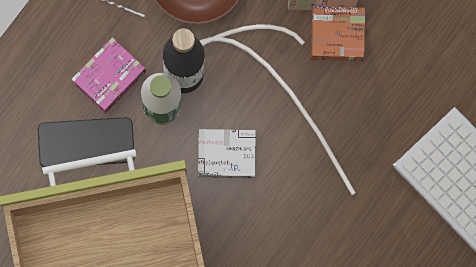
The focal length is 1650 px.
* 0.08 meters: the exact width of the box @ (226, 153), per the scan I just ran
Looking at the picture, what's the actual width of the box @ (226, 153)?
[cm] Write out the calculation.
Real size ≈ 8.0 cm (from the question)
There's nothing to calculate: the width is 8.0 cm.
